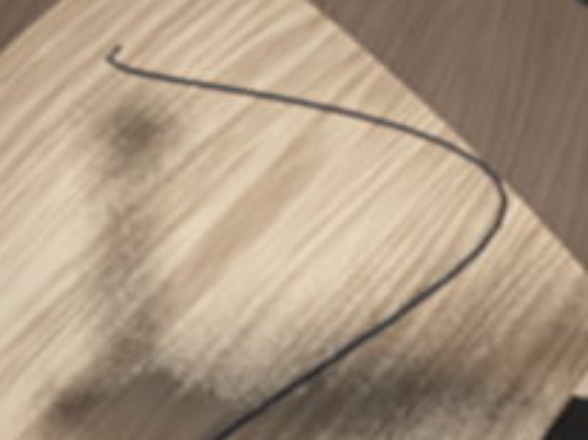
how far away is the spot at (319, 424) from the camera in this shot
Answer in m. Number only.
0.281
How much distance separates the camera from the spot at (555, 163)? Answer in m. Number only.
0.334
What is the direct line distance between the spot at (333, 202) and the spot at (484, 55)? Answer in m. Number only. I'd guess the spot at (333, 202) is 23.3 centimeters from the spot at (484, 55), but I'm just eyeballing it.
0.141
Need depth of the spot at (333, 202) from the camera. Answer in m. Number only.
0.305
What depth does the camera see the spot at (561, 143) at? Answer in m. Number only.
0.338
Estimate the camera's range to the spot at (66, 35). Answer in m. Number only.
0.301
